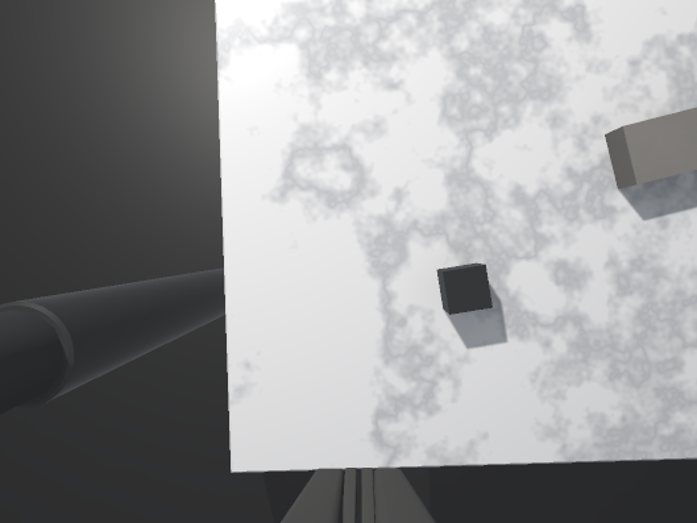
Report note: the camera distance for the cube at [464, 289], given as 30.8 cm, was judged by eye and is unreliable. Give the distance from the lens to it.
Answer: Close to 38.9 cm.
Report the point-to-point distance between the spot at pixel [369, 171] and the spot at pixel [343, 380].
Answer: 18.3 cm or so.
